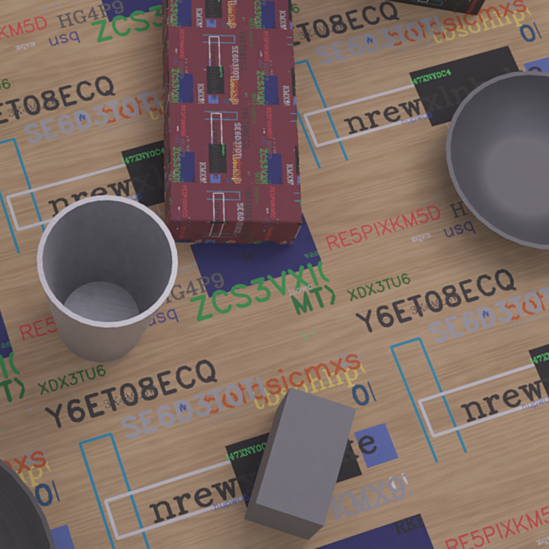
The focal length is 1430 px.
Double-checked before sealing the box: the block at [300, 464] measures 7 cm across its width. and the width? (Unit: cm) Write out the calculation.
Physical size = 7.0 cm (as stated)
No estimate is needed, so the answer is 7.0 cm.
